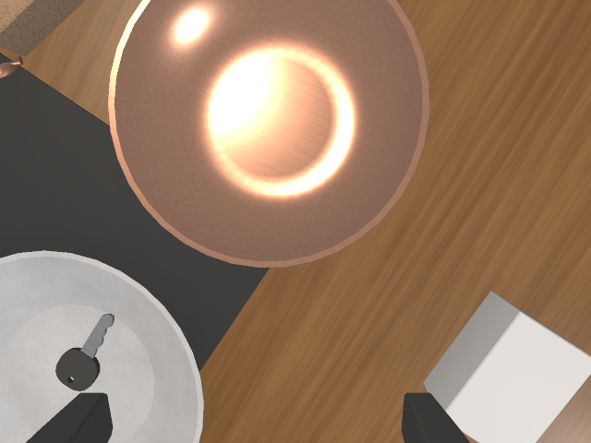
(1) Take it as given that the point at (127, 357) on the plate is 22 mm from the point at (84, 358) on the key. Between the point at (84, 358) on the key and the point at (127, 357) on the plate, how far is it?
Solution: 22 mm
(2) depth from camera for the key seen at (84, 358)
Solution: 216 mm
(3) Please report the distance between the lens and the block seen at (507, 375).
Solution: 177 mm
